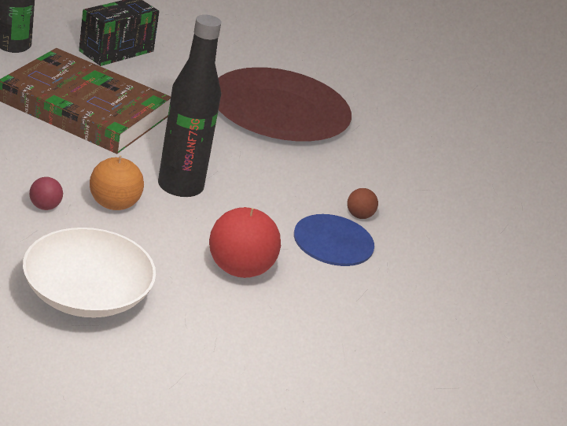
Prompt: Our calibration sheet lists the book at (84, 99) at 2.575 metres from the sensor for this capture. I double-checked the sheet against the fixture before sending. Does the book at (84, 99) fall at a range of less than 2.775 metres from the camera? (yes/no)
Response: Yes.

